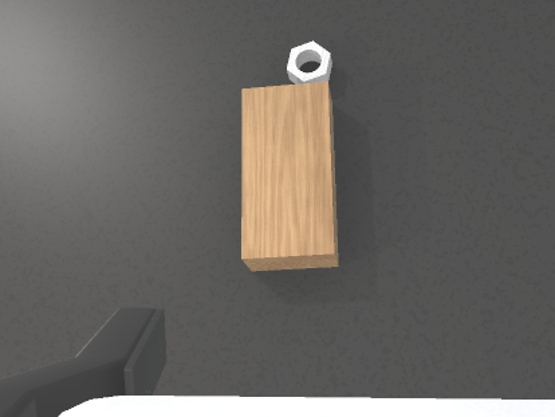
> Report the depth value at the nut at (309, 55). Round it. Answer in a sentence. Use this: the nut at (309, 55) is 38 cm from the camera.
That's given as 38 cm.
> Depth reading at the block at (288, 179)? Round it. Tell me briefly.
Depth: 34 cm.
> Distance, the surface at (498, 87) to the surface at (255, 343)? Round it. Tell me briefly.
Straight line: 18 cm.
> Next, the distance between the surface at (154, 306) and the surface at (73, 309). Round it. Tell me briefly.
4 cm
